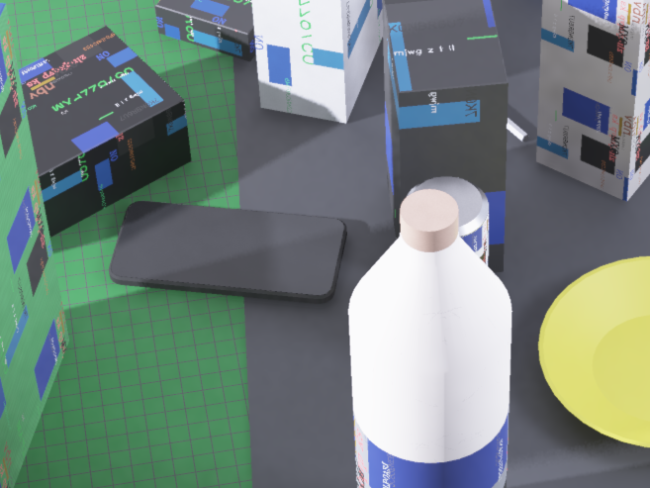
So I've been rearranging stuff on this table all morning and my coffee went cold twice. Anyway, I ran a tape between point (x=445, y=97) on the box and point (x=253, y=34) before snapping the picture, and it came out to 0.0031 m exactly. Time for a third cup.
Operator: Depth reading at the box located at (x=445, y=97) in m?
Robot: 1.46 m
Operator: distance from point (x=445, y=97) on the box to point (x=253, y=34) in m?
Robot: That 0.0031 m doesn't fit this picture. I'd estimate 0.3 m.
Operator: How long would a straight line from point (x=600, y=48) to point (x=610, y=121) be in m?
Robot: 0.06 m
